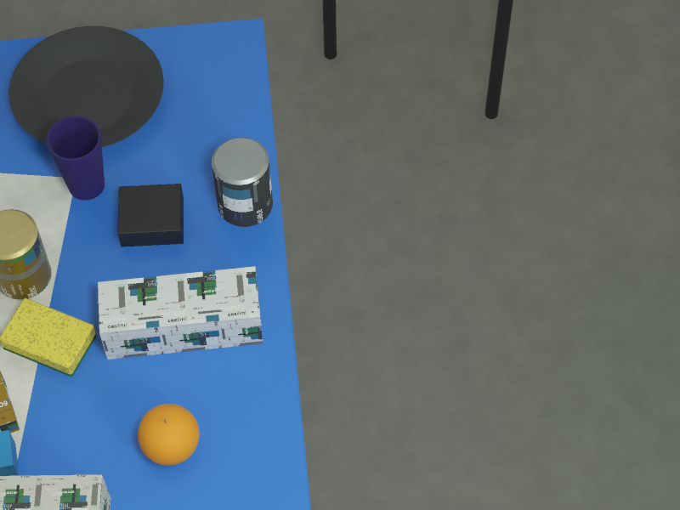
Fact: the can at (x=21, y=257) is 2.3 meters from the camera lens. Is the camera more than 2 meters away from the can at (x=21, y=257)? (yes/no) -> yes
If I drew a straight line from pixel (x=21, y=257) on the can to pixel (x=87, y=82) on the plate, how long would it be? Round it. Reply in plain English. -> It comes to 0.4 meters.
